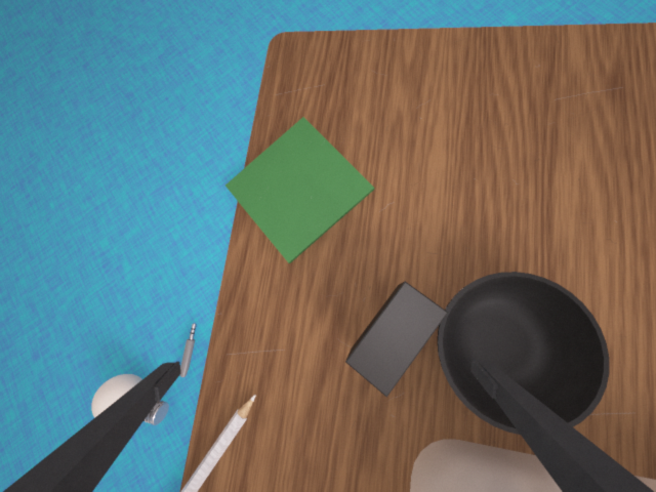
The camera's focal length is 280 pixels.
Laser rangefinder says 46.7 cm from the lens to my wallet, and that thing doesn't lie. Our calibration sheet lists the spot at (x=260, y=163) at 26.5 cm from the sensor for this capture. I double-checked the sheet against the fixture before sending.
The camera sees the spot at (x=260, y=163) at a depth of 26.5 cm.
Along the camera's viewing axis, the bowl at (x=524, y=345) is 20.5 cm out.
